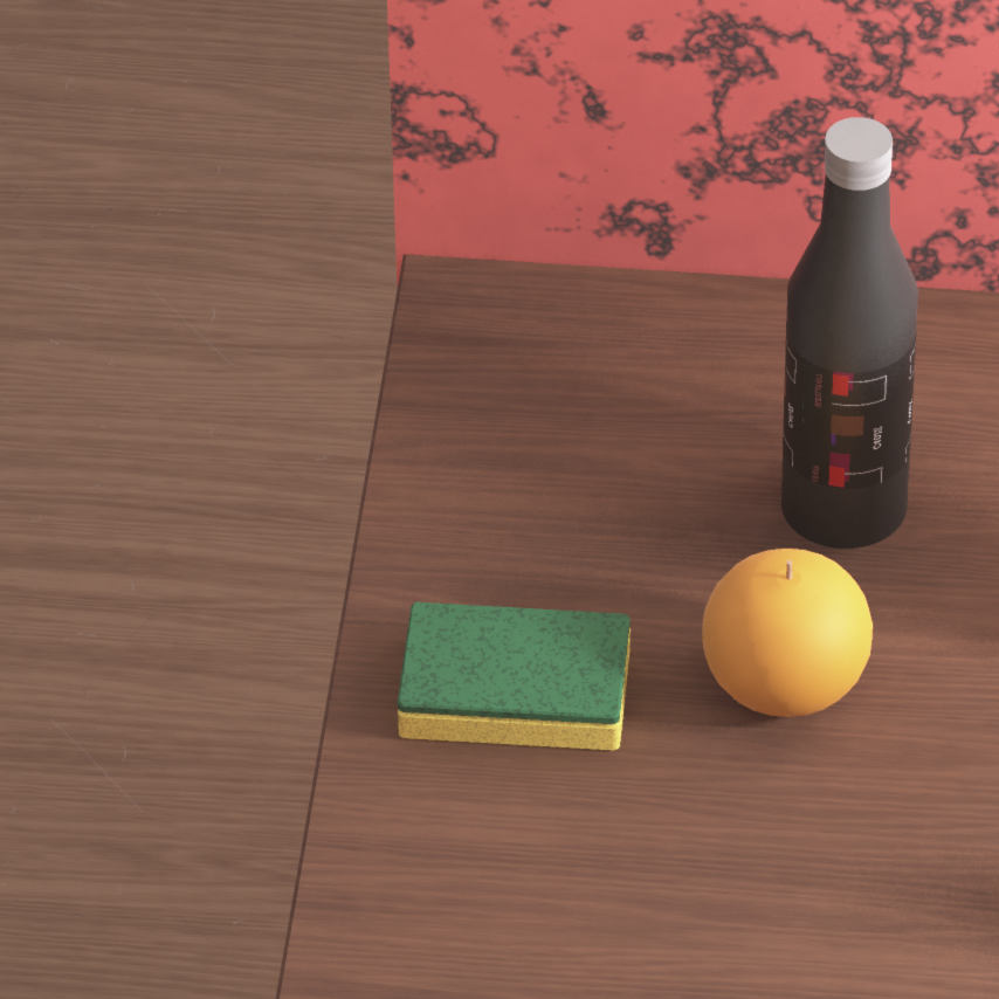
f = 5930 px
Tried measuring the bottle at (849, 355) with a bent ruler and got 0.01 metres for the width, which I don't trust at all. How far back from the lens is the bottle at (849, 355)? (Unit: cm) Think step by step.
True size: about 5.9 cm
Edges: (786, 330), (915, 335)
Size in the image = sqrt((915 - 786)^2 + (335 - 330)^2) = 129 px
Depth = focal length * true size / size in the image = 5930 * 5.9 / 129 = 271.2 cm
